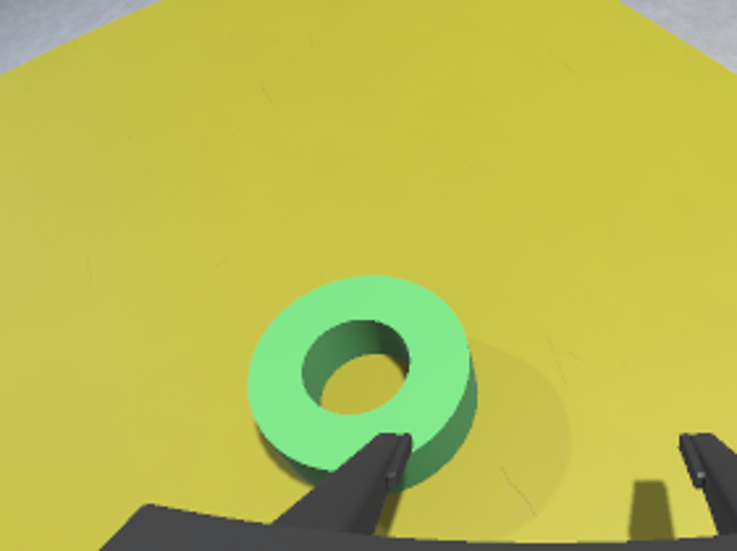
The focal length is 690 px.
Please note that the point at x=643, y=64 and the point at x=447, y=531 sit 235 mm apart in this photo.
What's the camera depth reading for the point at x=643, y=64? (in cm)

approximately 29.9 cm

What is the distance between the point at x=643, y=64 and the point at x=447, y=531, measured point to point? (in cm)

23.5 cm

